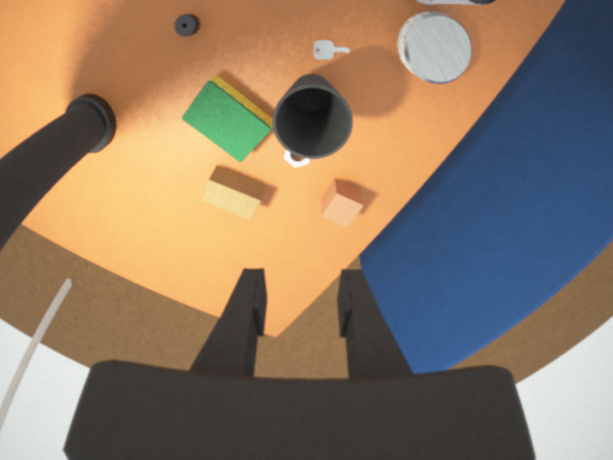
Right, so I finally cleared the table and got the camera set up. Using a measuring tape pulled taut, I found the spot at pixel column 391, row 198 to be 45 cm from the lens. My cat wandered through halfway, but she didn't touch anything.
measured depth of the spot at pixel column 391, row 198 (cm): 45
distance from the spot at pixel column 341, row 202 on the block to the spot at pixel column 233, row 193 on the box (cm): 14.2
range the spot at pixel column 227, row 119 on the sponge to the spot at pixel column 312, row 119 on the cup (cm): 10
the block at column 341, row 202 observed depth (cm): 40.6
